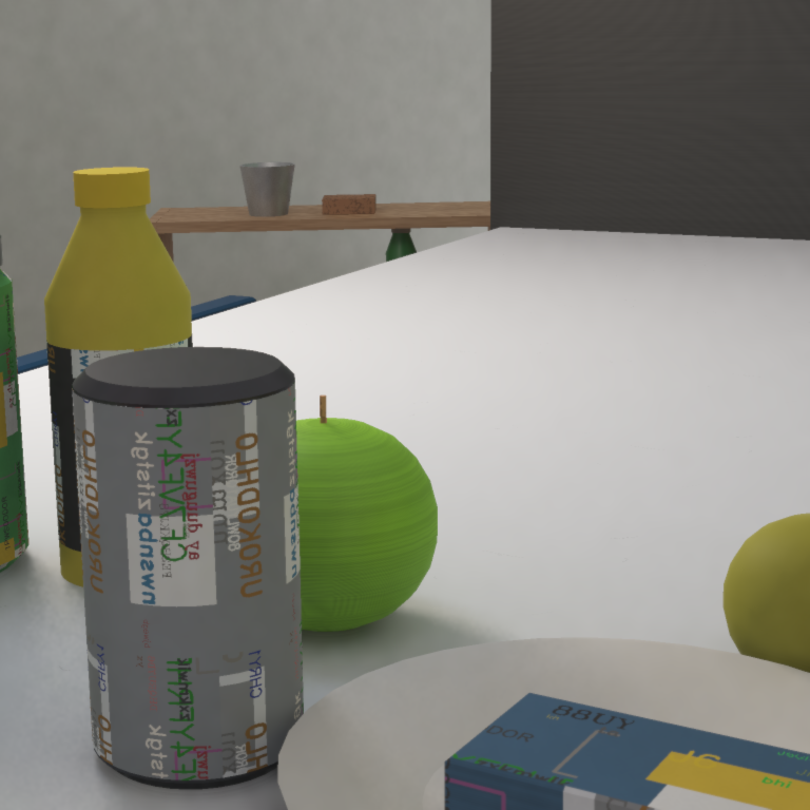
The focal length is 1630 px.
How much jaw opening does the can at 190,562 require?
0.064 m.
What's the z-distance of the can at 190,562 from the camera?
0.463 m.
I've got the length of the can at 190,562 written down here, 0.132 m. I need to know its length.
0.132 m.
